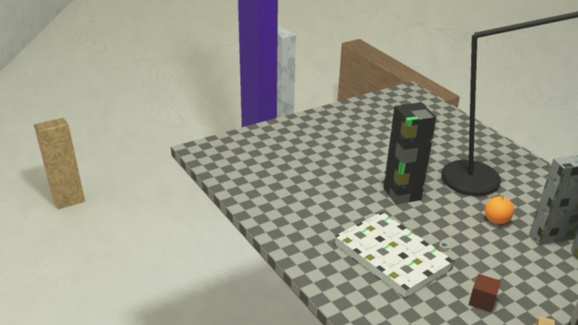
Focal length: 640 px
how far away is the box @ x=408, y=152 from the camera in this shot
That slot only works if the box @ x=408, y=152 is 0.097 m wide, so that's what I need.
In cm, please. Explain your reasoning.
Physical size ≈ 8.9 cm
Edge pixels: (388, 151), (429, 156)
Apparent size = √((429 - 388)² + (156 - 151)²) = 41 px
Distance from the camera = focal length · physical size / apparent size = 640 · 8.9 / 41 = 138.9 cm
